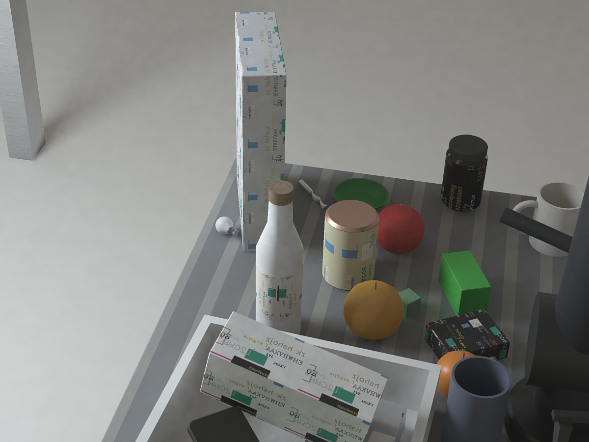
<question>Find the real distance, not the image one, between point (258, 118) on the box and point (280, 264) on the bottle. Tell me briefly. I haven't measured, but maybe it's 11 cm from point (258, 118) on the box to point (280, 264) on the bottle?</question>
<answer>That's roughly 22 cm.</answer>
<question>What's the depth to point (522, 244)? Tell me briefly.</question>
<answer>Roughly 156 cm from the viewpoint.</answer>
